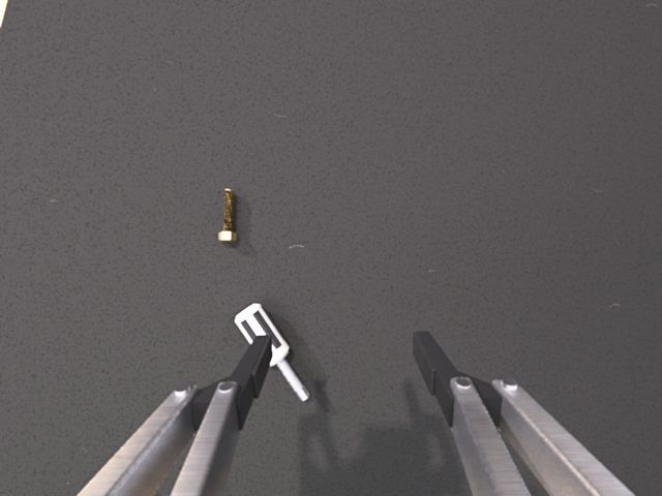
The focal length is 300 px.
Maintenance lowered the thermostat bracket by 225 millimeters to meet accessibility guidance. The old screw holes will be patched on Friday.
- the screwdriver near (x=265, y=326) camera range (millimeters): 238
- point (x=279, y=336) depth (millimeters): 246
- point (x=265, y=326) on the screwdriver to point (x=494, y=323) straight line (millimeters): 217
